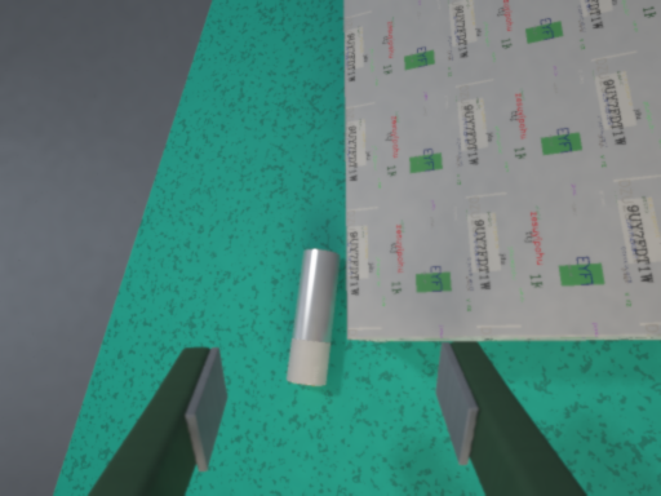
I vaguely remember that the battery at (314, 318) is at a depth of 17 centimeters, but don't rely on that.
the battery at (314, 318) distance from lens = 21 centimeters
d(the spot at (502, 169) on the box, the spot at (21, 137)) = 194.3 centimeters
